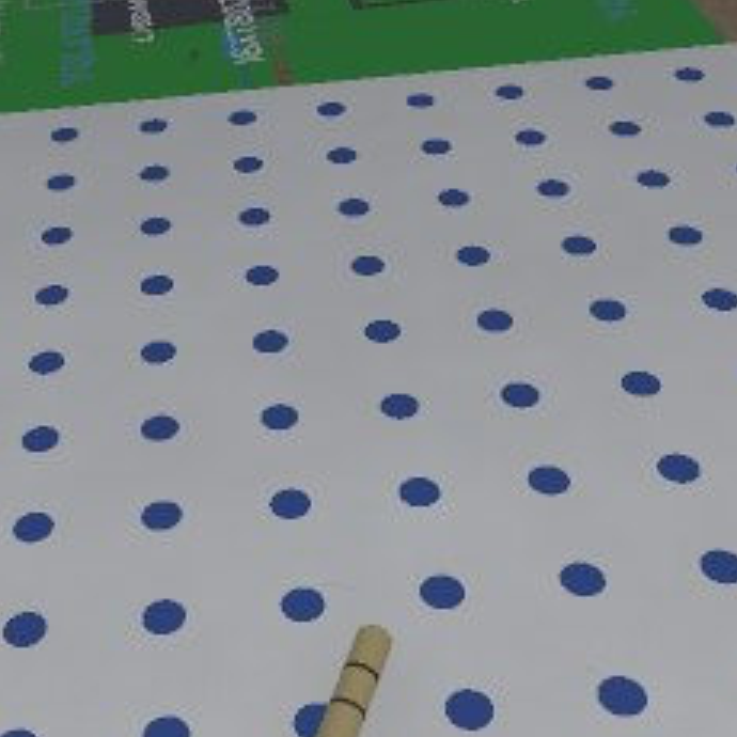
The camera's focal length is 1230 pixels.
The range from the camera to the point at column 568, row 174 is 13.1 in.
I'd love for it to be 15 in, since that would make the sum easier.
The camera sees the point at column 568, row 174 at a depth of 13.1 in.
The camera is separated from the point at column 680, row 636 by 8.6 in.
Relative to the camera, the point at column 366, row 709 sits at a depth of 7.8 in.
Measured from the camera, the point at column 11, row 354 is 10.9 in away.
